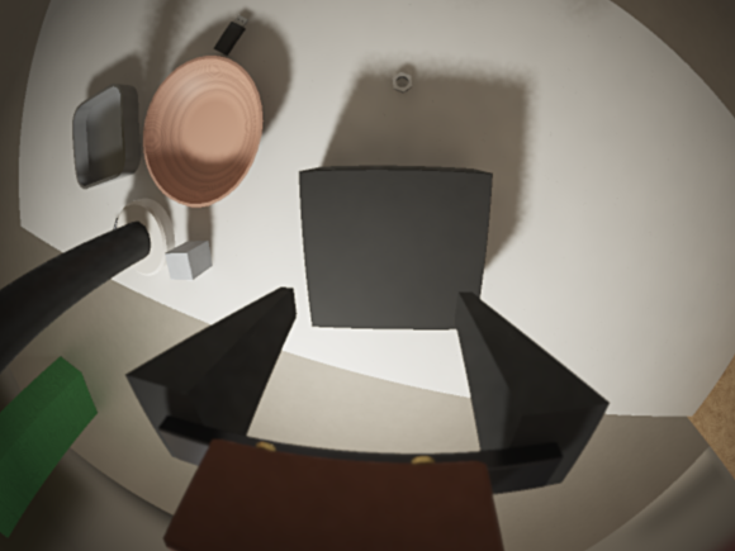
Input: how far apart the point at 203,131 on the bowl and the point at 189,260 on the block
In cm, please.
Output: 12.9
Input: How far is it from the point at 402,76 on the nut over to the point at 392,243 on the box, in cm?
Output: 14.7
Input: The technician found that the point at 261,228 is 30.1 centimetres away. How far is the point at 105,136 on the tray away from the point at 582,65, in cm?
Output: 54.3
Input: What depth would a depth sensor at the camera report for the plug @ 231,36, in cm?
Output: 22
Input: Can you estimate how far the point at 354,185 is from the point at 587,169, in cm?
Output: 23.1
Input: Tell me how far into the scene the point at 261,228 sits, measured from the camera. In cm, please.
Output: 30.1
